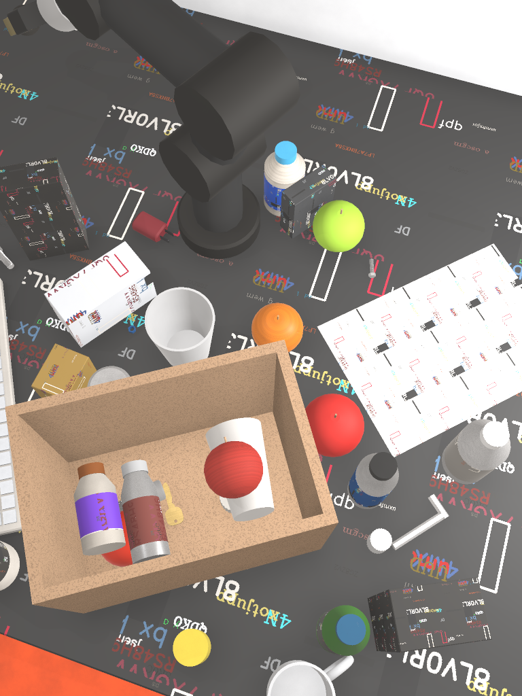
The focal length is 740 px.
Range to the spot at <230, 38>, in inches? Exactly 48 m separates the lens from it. About 48.5 inches, going by the photo. Is 48 m a typo?
